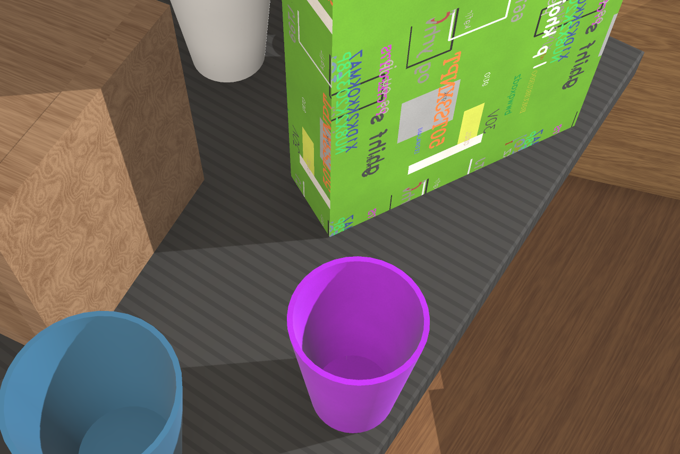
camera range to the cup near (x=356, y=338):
0.527 m.
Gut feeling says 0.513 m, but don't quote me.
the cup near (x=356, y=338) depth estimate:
0.527 m.
